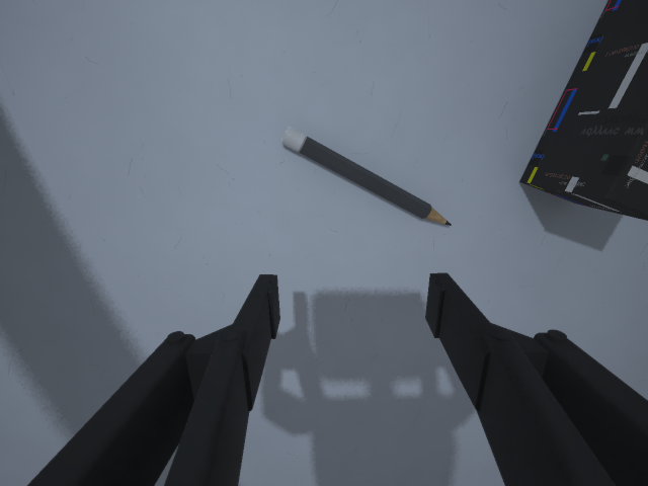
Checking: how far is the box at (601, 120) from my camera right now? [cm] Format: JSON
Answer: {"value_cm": 17.1}
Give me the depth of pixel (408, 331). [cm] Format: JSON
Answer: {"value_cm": 24}
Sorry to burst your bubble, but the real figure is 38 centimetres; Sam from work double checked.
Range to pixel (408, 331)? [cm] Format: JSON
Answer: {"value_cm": 38}
